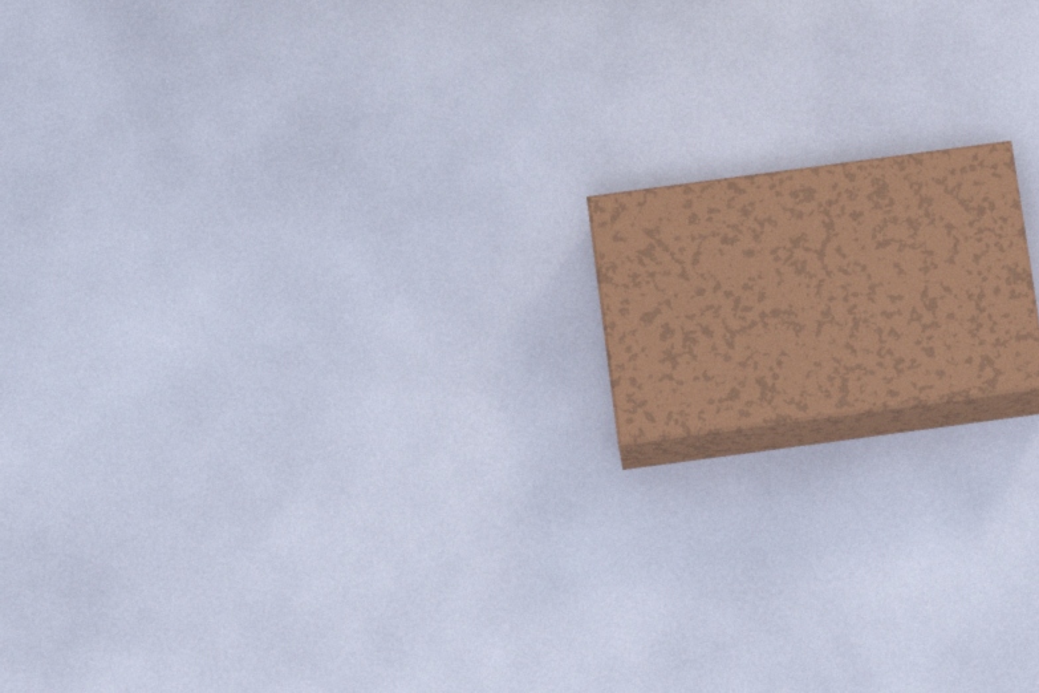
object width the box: 0.062 m
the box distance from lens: 1.161 m
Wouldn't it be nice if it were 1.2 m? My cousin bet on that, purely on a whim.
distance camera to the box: 1.161 m
